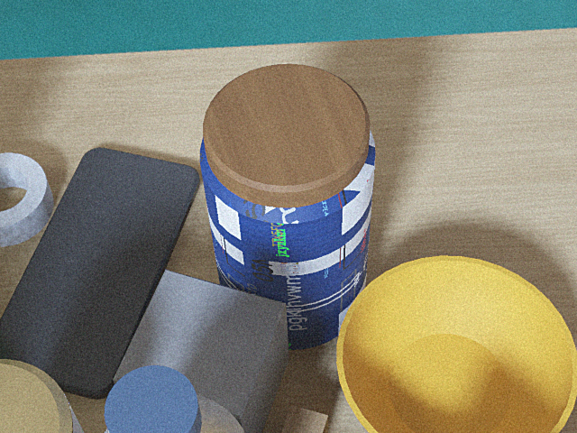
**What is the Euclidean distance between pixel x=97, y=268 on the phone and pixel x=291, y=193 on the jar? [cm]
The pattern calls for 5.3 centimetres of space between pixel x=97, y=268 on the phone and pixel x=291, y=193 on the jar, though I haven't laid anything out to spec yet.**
Roughly 17.8 centimetres in a straight line.

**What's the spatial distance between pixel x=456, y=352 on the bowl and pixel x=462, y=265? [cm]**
4.6 centimetres

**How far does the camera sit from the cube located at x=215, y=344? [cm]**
Close to 44.9 centimetres.

